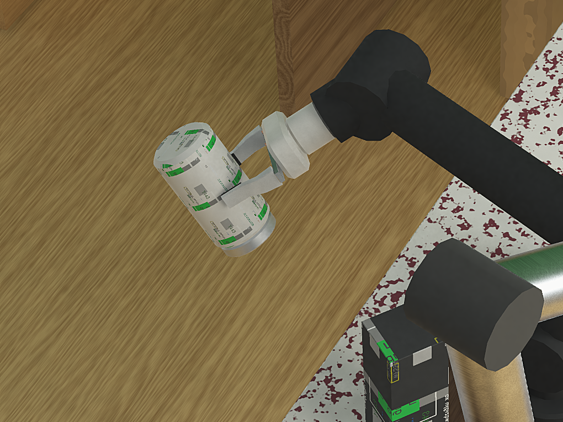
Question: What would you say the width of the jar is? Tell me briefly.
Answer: I'd put it at 0.08 m.

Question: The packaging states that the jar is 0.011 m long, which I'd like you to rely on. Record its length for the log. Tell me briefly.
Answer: I think there's been a mix-up: it looks like 0.16 m, not 0.011 m.

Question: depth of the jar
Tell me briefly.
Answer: 2.76 m from the camera.

